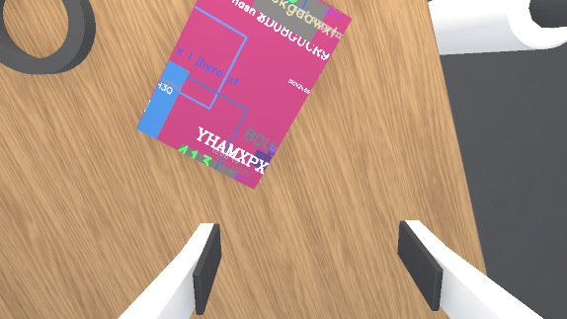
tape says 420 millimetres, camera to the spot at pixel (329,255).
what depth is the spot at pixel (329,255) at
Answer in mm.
420
